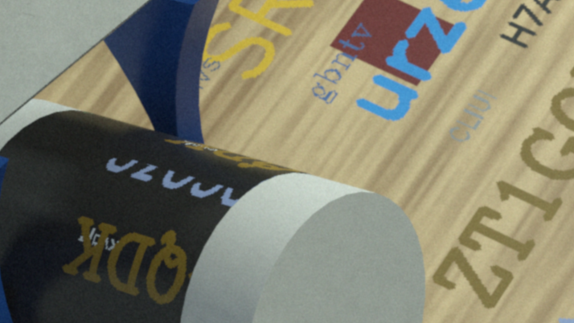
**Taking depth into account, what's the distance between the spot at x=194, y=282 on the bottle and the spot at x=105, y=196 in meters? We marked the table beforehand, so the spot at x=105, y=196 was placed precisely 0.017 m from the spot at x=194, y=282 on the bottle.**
0.017 m

